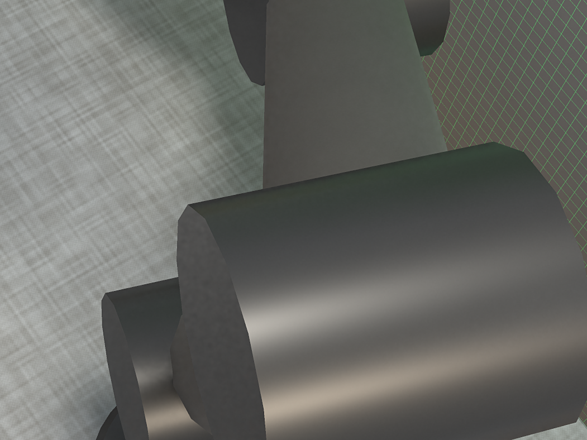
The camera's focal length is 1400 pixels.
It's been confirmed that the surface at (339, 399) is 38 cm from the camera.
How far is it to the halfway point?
That would be 19 cm.
